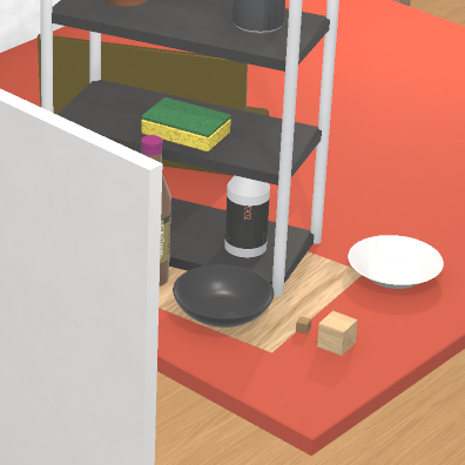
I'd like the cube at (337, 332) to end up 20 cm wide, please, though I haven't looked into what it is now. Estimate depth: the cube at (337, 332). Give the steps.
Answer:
Actual size ≈ 5.4 cm
Edge pixels: (319, 326), (354, 339)
Size in pixels = √((354 - 319)² + (339 - 326)²) = 37 px
Focal length ≈ 1900 px
Distance = focal length × actual size / size in pixels = 1900 × 5.4 / 37 = 277.3 cm
